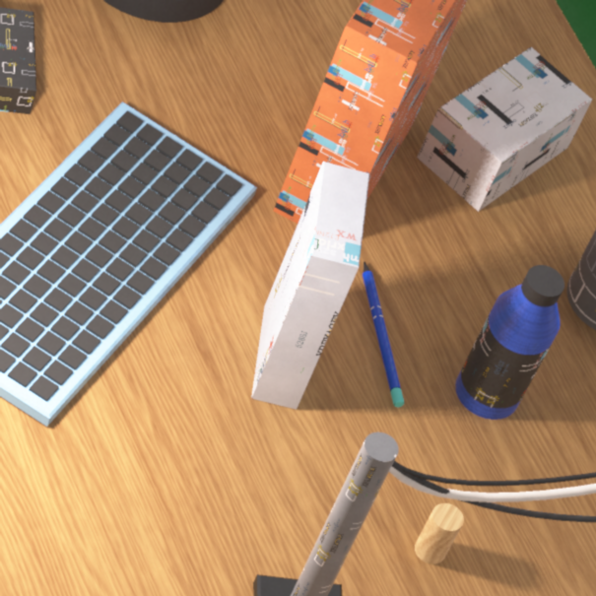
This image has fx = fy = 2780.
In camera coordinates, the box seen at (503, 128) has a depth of 2.28m.
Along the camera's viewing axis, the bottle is 2.1m out.
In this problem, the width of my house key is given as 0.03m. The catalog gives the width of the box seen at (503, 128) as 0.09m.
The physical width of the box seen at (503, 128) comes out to 0.09m.
